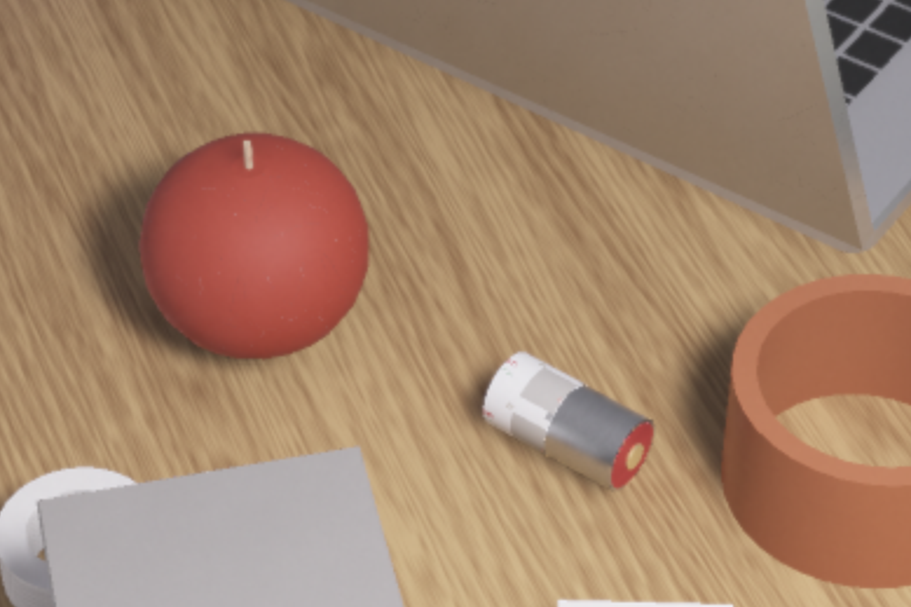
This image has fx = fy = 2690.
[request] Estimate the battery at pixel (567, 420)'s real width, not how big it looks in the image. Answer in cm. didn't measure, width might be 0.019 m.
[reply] 2.5
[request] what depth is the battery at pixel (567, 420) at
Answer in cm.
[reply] 85.6
